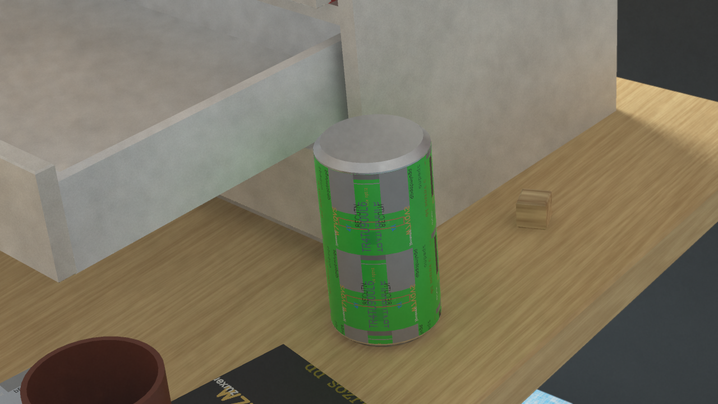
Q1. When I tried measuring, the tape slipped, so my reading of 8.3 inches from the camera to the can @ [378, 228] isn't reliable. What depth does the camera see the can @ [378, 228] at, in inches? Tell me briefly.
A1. Approximately 31.5 inches.

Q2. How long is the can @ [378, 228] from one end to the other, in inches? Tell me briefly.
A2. 5.3 inches.

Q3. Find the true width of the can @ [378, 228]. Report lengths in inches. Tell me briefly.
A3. It's about 2.5 inches across.

